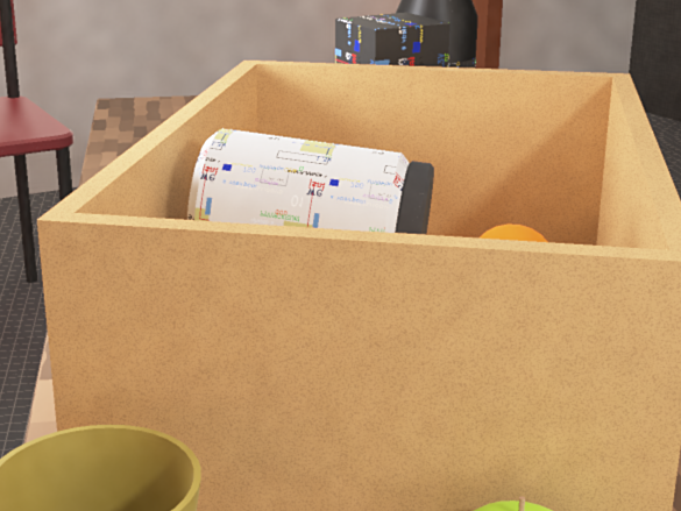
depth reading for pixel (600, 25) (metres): 4.256
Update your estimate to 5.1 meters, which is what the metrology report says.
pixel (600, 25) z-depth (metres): 5.1
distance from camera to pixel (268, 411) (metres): 0.629
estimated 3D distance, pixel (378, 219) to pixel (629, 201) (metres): 0.187
